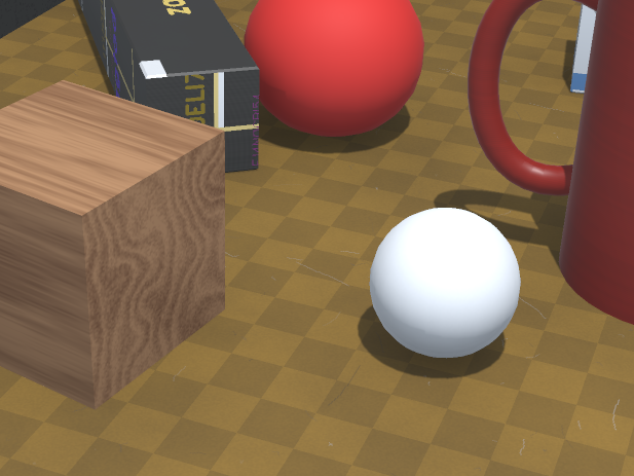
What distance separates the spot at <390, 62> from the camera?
0.459 meters
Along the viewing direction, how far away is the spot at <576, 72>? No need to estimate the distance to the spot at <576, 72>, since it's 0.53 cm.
It looks closer to 0.532 meters, so I'd double-check that 0.53 cm.
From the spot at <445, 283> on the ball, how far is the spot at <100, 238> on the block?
0.092 meters
